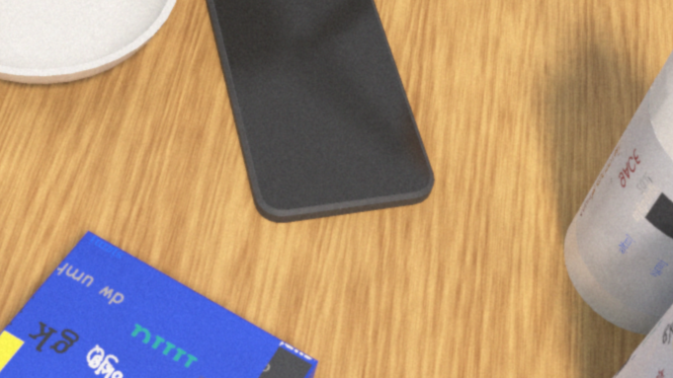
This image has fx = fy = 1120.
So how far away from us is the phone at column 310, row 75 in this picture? 17.7 inches
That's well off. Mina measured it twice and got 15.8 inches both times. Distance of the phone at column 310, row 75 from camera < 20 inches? Yes
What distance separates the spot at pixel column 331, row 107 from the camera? 15.5 inches
